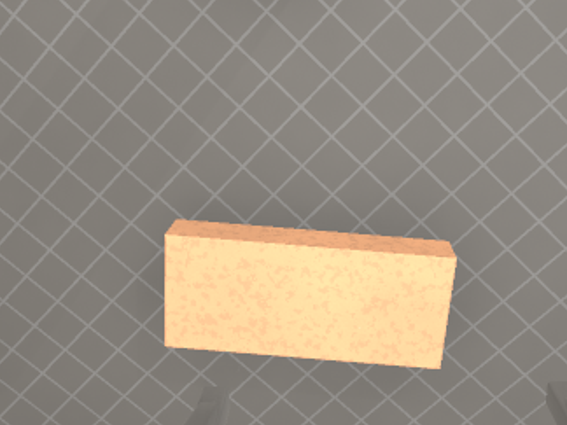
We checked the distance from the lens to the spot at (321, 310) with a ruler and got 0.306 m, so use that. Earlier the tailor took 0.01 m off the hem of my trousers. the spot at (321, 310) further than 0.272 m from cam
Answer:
yes
